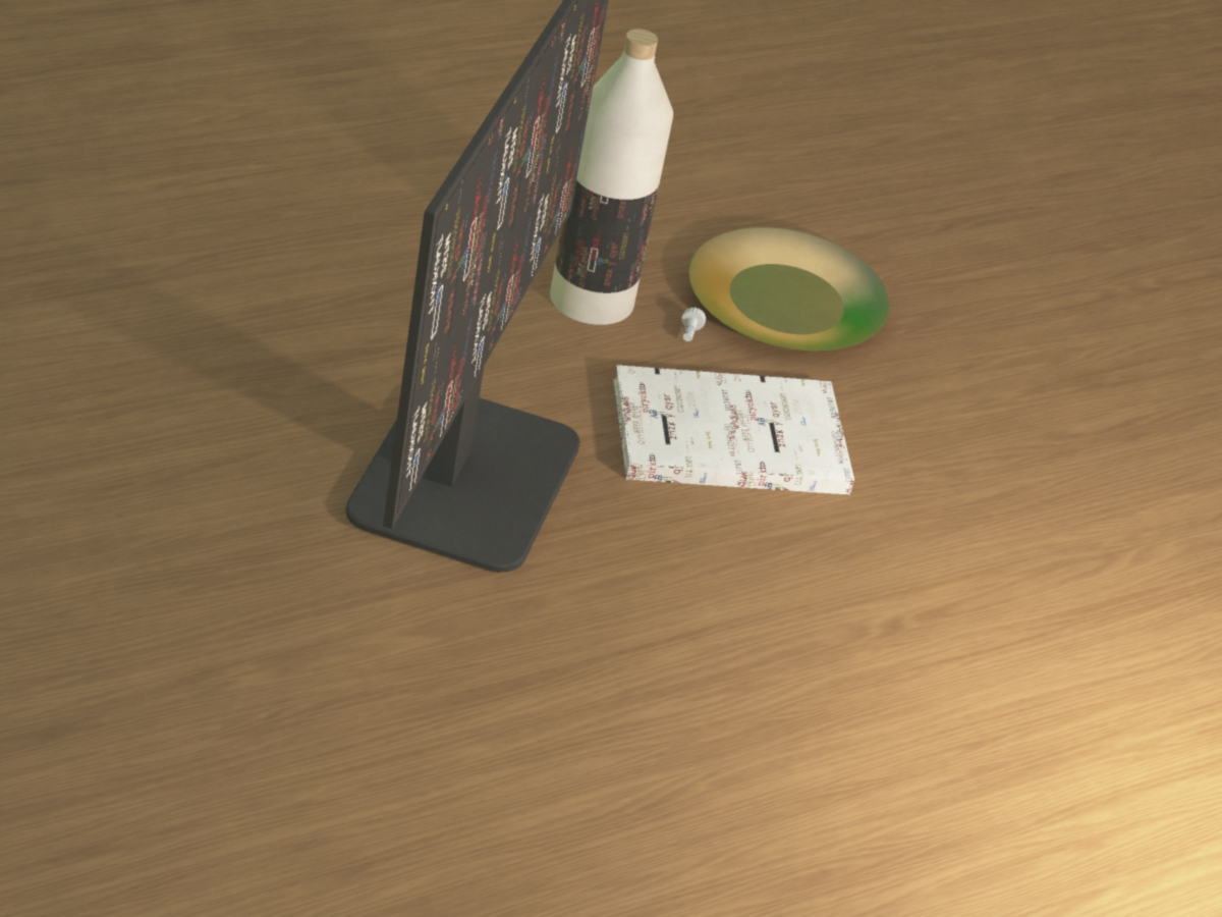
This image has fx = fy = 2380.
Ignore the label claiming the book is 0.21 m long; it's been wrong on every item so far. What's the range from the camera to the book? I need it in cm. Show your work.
True span: about 22.1 cm
Opposite edges: (619, 422), (843, 437)
Span in the image = sqrt((843 - 619)^2 + (437 - 422)^2) = 225 px
Depth = focal length * true span / span in the image = 2380 * 22.1 / 225 = 233.8 cm
